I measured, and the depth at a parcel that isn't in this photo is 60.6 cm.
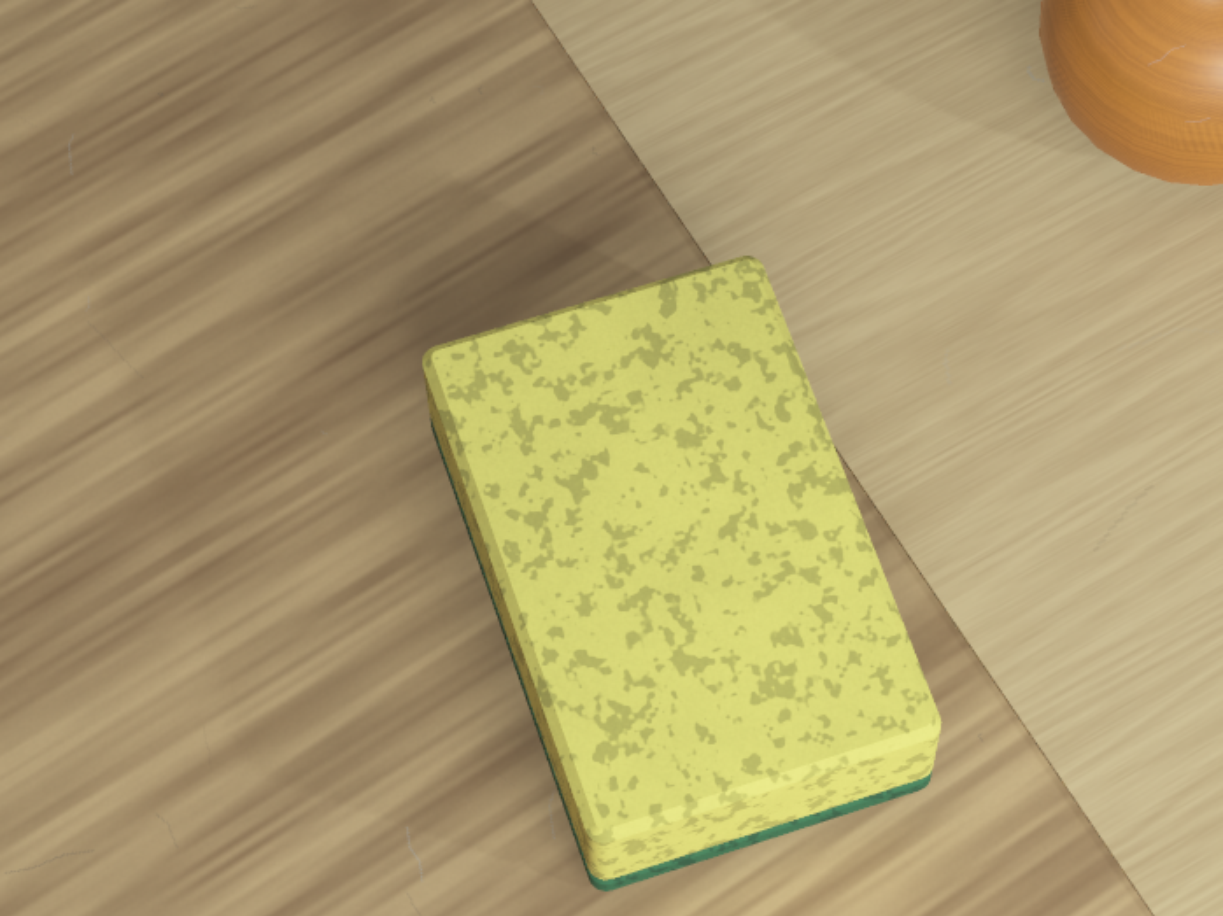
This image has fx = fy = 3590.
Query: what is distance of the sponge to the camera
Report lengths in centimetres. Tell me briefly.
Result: Approximately 68.7 cm.
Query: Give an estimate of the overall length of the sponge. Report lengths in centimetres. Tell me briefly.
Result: Roughly 11.2 cm.
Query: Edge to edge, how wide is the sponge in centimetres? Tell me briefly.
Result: I'd say 7.2 cm.
